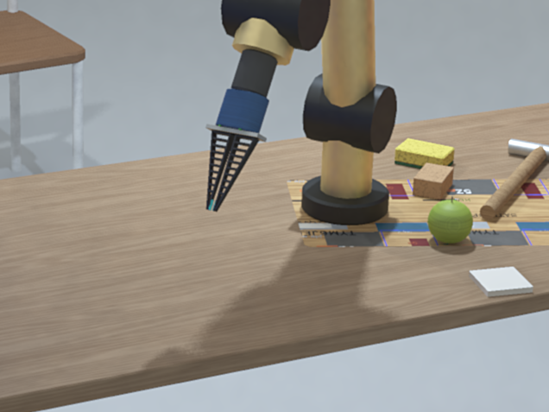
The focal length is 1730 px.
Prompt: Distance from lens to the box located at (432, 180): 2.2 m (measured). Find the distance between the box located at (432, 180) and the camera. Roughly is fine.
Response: 2.2 m.

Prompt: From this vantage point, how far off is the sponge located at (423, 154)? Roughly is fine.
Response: Approximately 2.3 m.

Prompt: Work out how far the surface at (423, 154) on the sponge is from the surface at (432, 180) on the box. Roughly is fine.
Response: Approximately 0.1 m.

